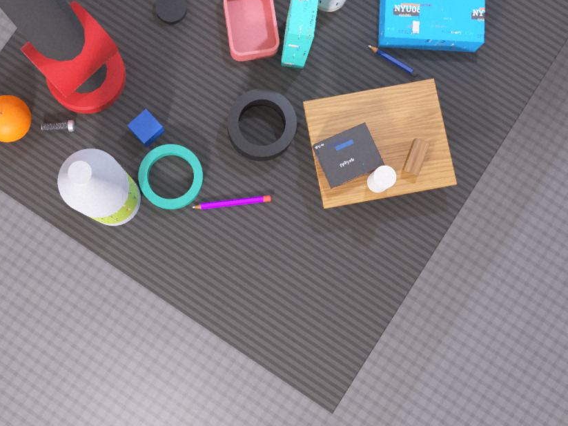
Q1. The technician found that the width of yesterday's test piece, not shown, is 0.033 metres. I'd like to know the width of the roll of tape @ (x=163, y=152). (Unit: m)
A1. 0.1

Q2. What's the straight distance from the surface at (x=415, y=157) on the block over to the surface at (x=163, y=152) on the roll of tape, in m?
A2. 0.4

